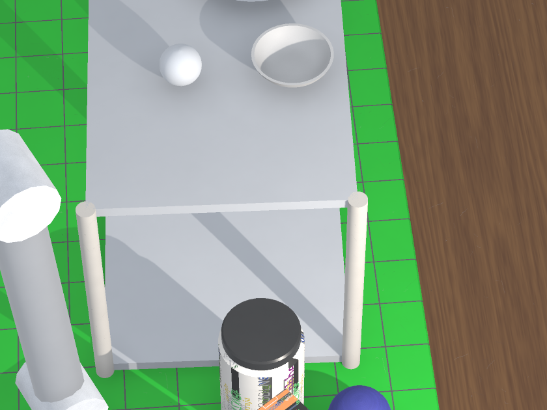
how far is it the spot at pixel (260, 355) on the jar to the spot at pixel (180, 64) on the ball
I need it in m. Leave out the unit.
0.3
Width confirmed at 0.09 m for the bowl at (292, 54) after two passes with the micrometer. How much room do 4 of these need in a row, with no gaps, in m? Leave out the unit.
0.36
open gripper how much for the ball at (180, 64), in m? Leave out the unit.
0.05
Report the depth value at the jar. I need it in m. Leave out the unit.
2.28
